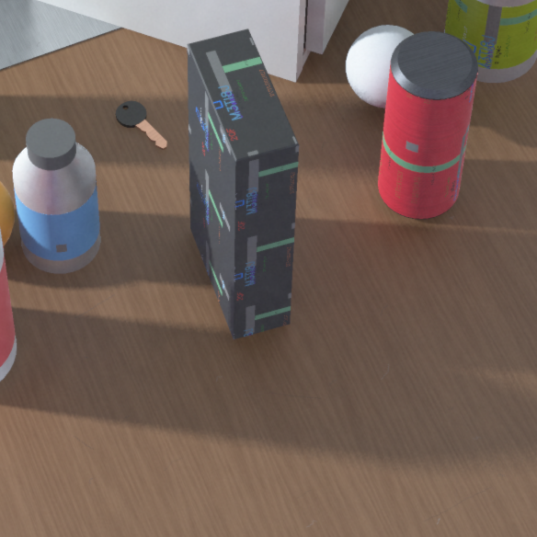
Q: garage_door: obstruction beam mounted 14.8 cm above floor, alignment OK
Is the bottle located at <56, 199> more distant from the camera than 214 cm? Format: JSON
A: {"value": false}
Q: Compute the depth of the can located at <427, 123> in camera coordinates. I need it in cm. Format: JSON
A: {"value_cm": 132}
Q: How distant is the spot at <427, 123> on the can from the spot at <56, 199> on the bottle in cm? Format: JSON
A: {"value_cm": 23}
